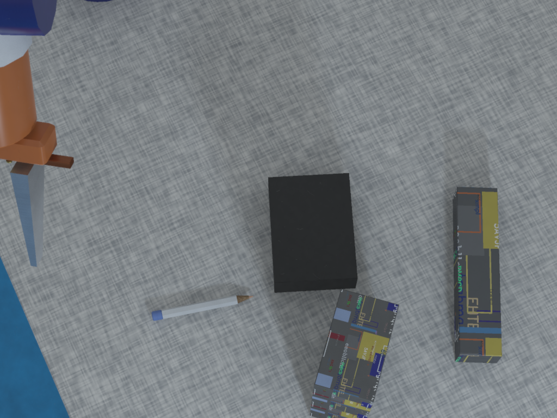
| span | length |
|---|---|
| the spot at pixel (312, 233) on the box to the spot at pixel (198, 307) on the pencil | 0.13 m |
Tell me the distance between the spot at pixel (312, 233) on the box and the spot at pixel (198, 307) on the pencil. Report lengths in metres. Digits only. 0.13
